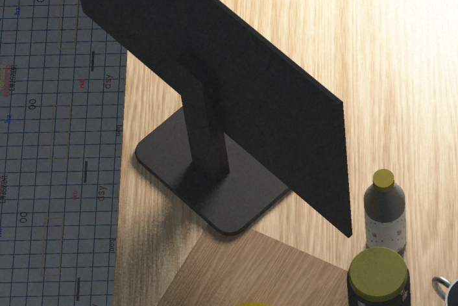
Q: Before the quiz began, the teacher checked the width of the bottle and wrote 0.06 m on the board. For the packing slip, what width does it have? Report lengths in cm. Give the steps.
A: Actual size ≈ 6.0 cm (from the question)
There's nothing to calculate: the width is 6.0 cm.
